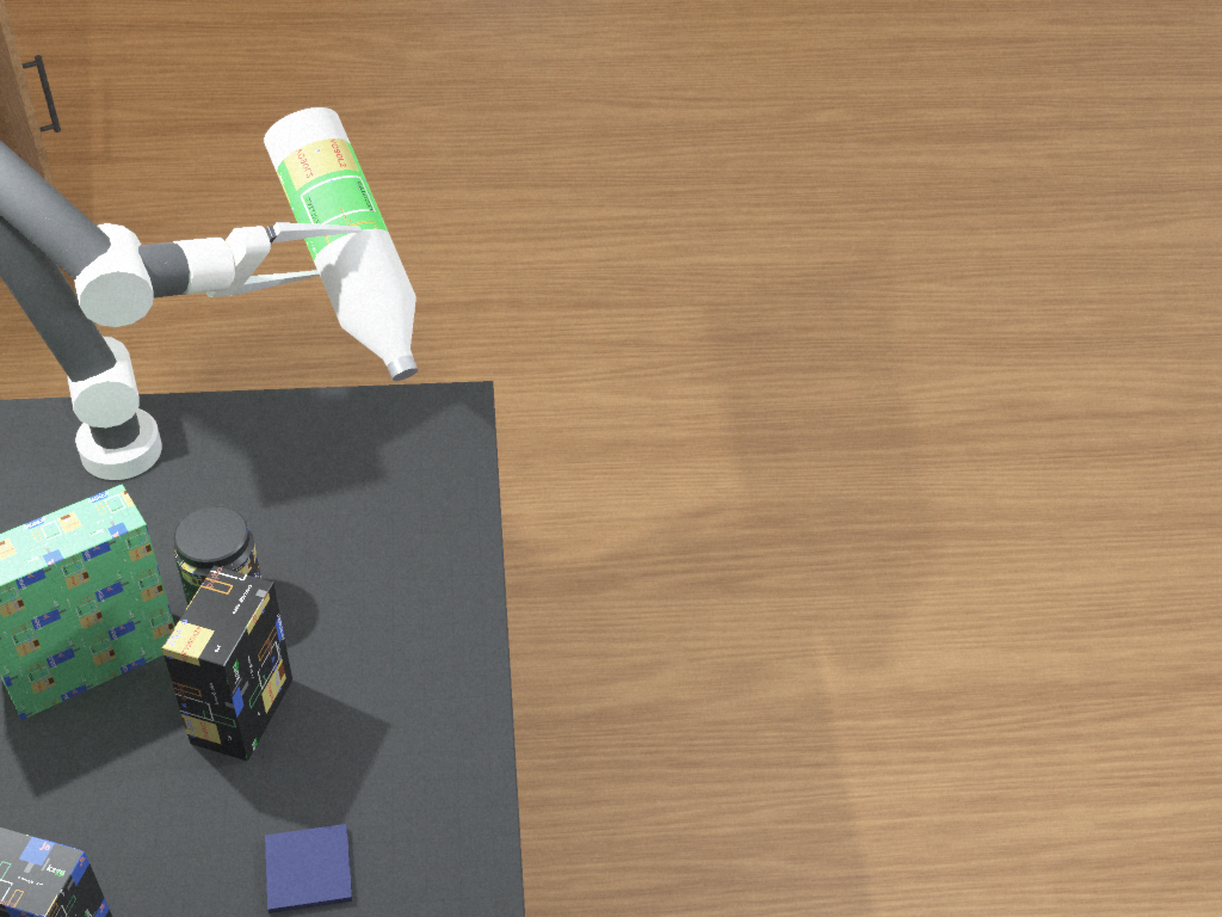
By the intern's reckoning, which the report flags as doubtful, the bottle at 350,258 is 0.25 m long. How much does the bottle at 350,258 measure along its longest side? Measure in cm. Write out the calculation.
Depth ~ 168.0 cm
Edges: (295, 112), (406, 377)
Size in the image = sqrt((406 - 295)**2 + (377 - 112)**2) = 287 px
Focal length ~ 1550 px
Physical size = depth * size in the image / focal length = 168.0 * 287 / 1550 = 31.1 cm
